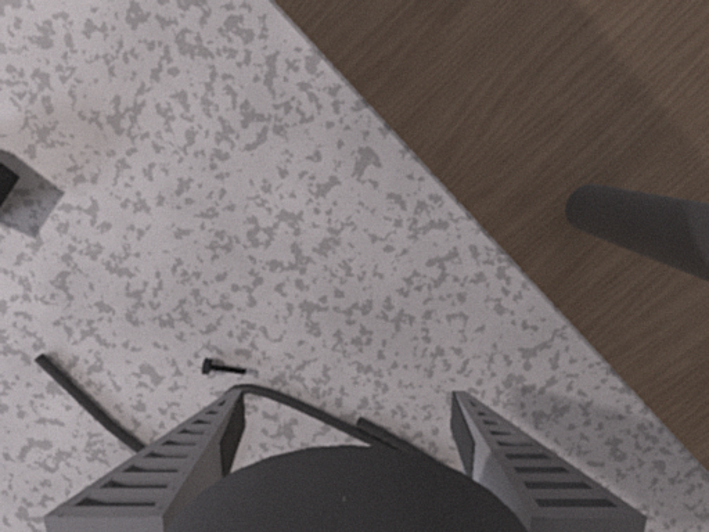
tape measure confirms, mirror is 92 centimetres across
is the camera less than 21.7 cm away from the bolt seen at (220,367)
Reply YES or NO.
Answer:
NO.
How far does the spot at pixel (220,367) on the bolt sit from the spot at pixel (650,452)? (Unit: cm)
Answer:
About 25.9 cm.
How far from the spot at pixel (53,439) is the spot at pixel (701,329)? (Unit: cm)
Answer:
About 109.9 cm.
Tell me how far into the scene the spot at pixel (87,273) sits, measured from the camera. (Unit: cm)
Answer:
About 27.3 cm.
